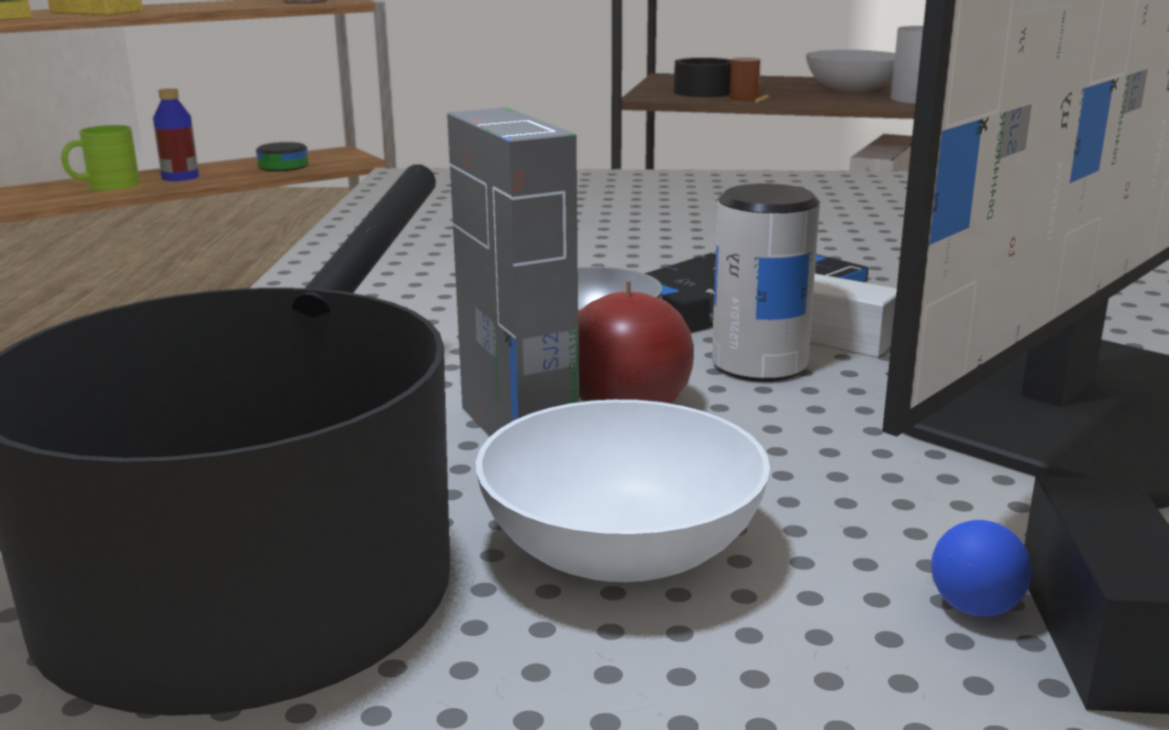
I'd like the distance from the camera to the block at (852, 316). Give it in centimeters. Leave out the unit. 80.6
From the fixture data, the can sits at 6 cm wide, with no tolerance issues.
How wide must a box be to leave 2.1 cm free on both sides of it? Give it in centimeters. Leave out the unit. 10.2
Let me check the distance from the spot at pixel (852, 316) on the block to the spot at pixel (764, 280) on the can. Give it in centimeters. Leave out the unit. 9.7
